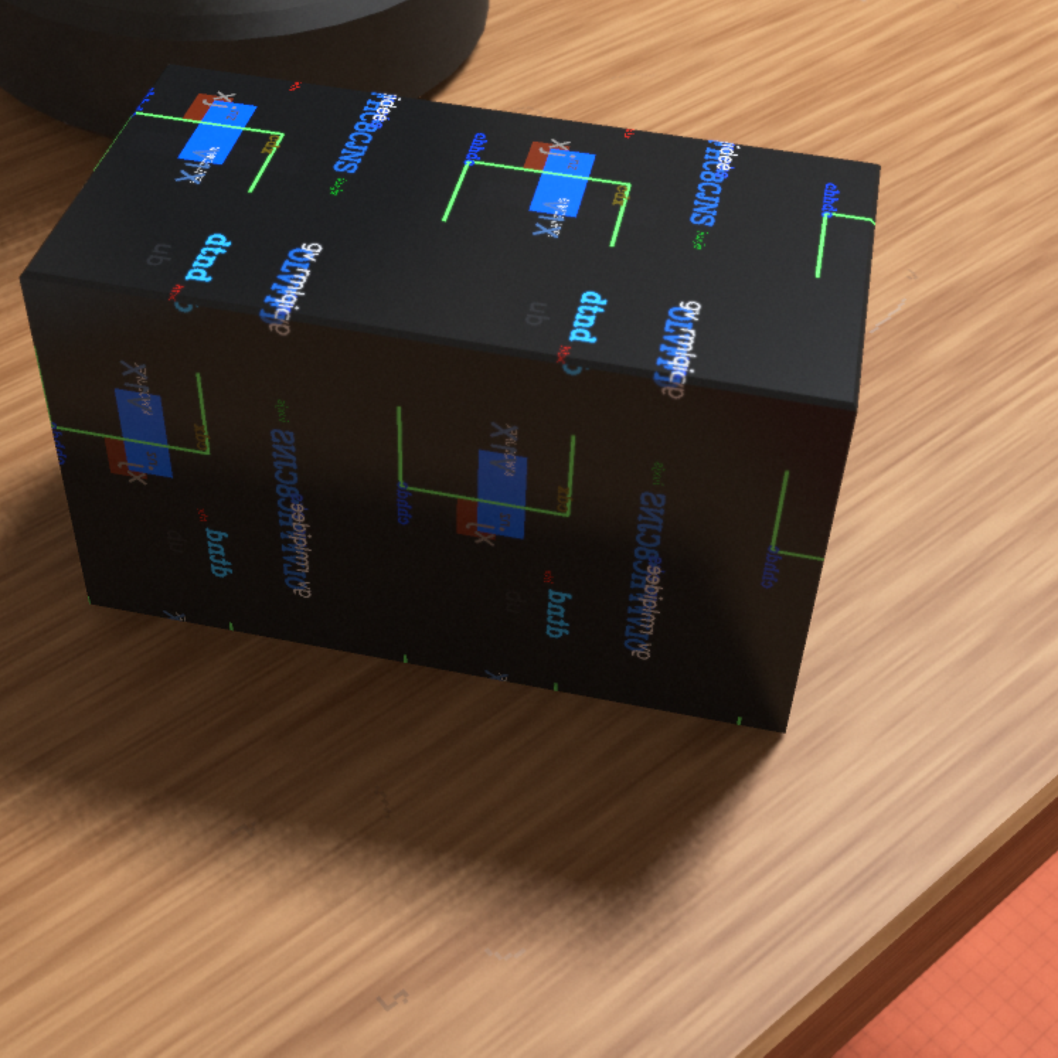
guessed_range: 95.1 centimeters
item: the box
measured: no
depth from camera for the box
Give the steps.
True span ≈ 12.0 cm
Edges: (24, 299), (847, 451)
Span in pixels = √((847 - 24)² + (451 - 299)²) = 837 px
Focal length ≈ 1700 px
Distance from the camera = focal length · true span / span in pixels = 1700 · 12.0 / 837 = 24.4 cm
